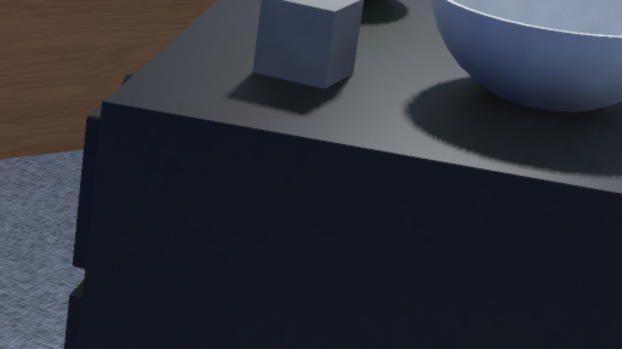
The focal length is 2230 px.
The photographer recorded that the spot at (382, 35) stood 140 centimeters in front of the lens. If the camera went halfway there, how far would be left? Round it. 70 centimeters.
